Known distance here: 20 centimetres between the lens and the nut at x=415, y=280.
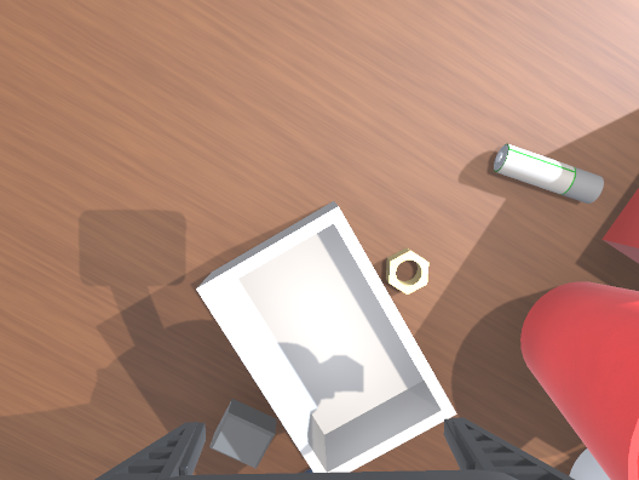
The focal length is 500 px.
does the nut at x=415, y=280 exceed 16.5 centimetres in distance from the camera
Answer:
yes
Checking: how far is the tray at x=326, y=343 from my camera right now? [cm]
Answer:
Depth: 20.6 centimetres.
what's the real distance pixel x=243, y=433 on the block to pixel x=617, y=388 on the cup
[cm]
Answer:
It comes to 13.3 centimetres.
